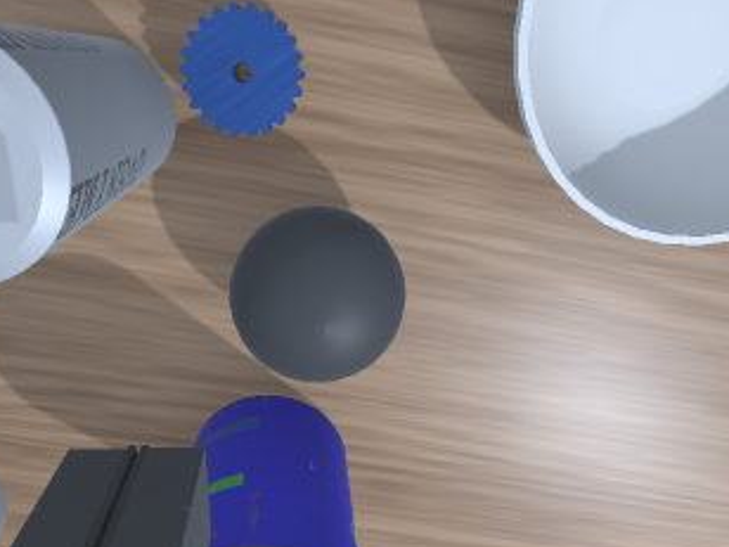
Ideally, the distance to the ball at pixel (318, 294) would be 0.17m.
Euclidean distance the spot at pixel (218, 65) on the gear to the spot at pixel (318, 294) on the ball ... 0.087m
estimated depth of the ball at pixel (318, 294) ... 0.211m
